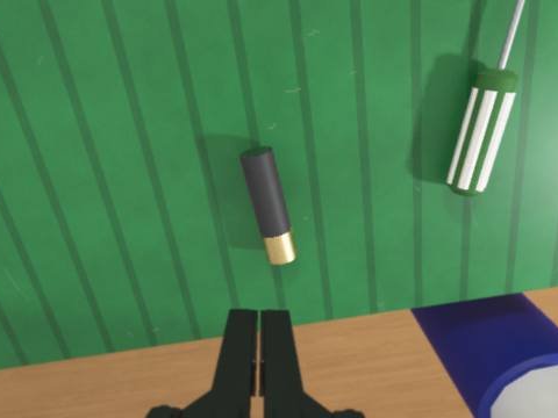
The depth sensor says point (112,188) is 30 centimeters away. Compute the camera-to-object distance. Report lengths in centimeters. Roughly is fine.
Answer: That's 30 centimeters.
